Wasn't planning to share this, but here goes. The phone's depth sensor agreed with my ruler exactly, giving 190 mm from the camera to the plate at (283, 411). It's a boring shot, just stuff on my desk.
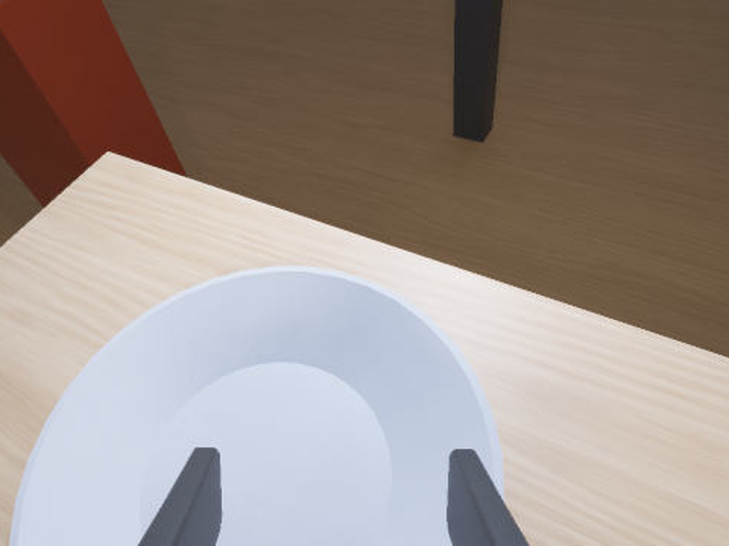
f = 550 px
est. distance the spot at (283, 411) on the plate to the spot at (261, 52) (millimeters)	1774
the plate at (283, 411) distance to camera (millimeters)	190
